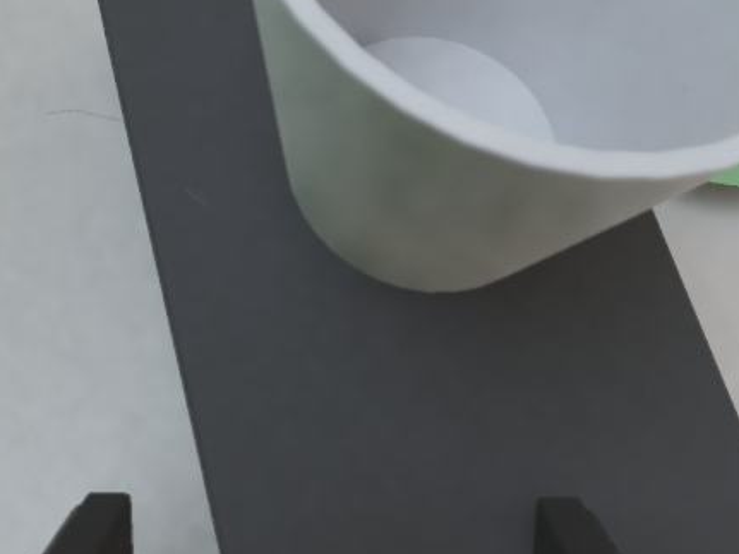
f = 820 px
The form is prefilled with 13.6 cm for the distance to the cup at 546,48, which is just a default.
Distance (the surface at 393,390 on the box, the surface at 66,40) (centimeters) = 17.1
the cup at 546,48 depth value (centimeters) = 17.3
